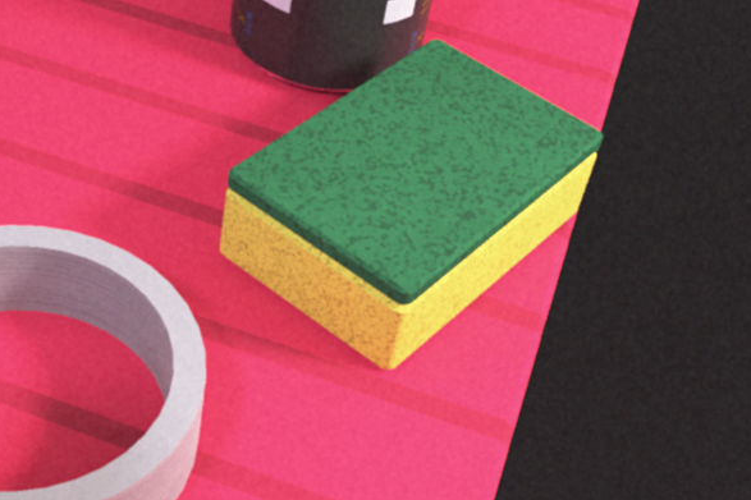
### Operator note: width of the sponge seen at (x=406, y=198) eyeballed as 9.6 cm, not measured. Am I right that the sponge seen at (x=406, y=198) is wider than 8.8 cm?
No.

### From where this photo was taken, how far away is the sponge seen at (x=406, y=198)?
36.7 cm.

